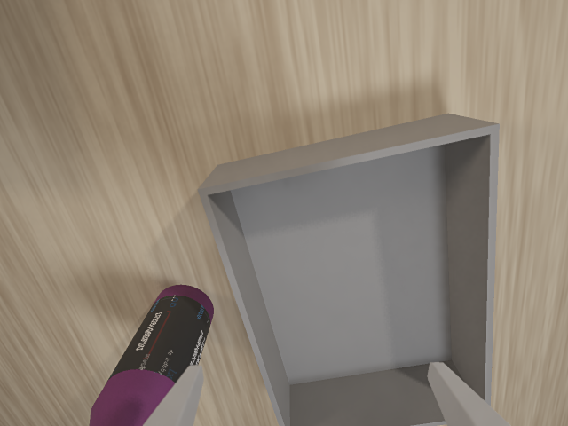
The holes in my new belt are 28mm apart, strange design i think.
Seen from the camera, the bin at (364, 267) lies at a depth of 268mm.
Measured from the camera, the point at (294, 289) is 278mm away.
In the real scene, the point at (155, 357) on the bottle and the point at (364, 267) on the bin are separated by 169mm, point to point.
